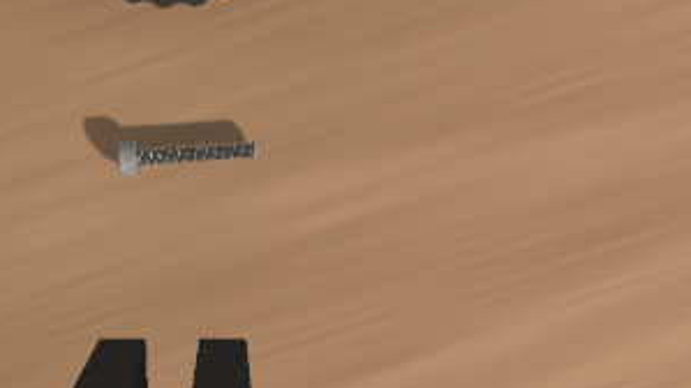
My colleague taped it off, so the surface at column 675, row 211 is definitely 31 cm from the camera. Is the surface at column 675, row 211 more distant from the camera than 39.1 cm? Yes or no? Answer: no
